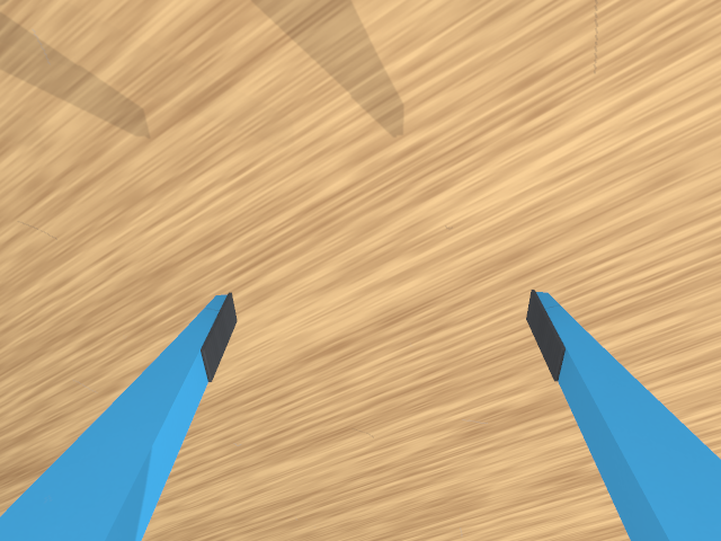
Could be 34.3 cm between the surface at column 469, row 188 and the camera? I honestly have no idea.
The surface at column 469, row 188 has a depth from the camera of 18 cm.
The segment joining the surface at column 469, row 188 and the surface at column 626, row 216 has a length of 6.1 cm.
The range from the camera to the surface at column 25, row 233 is 20.1 cm.
